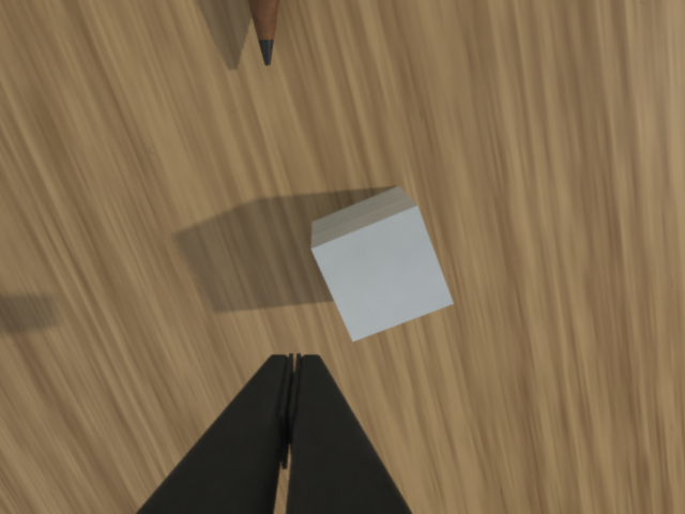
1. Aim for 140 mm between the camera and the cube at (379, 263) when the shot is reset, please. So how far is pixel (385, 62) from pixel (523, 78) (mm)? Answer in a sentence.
It's about 50 mm.
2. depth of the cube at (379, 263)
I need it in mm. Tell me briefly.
Somewhere near 157 mm.
